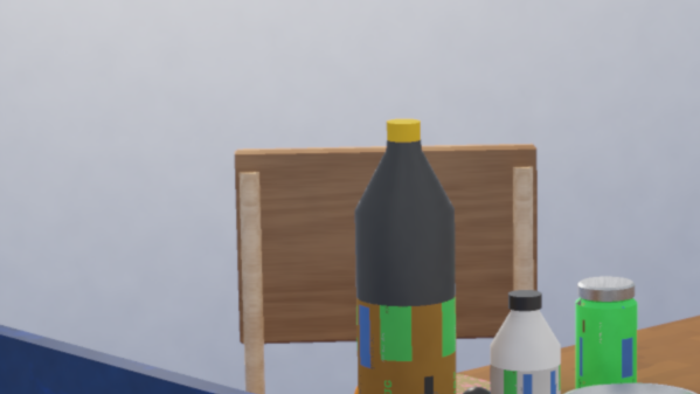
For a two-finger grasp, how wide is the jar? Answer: 0.06m
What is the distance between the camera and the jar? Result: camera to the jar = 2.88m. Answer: 2.88m
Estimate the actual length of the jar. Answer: 0.1m
